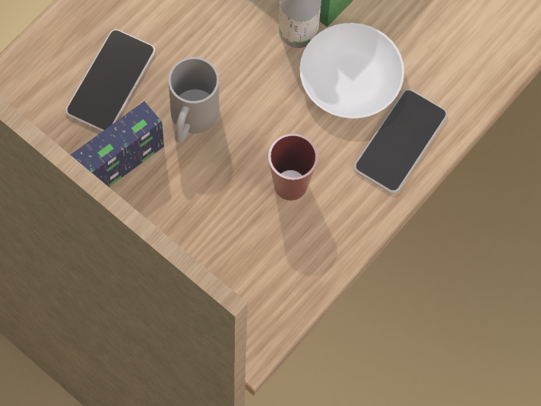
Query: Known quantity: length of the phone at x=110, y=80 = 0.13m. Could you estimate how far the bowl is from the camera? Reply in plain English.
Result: 2.35m.
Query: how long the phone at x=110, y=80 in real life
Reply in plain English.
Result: It's 0.13m long.
